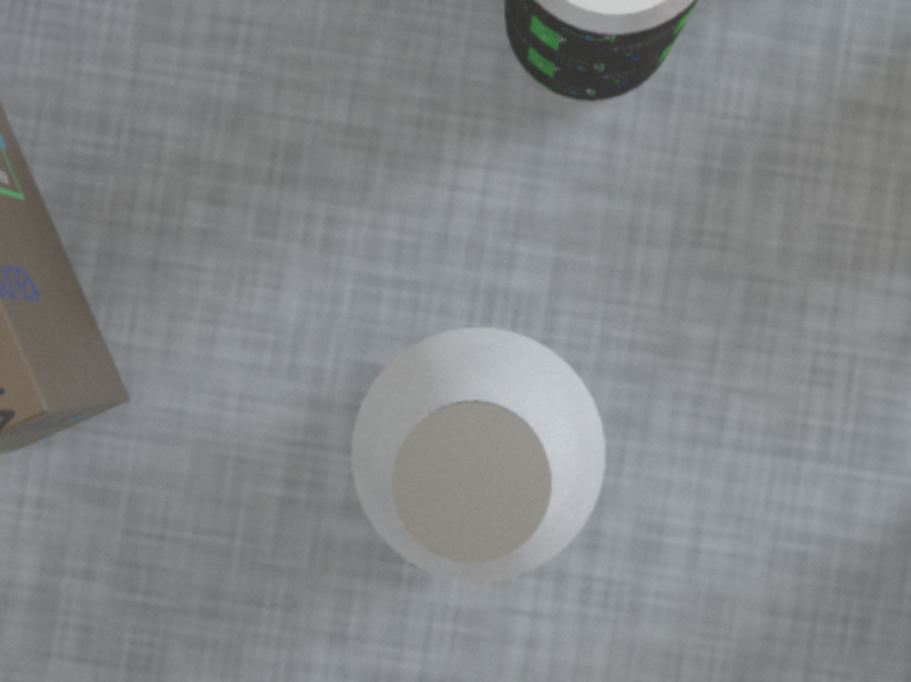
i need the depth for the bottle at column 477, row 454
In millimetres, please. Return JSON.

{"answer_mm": 354}

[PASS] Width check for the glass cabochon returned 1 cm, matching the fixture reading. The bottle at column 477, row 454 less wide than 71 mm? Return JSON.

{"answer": true}

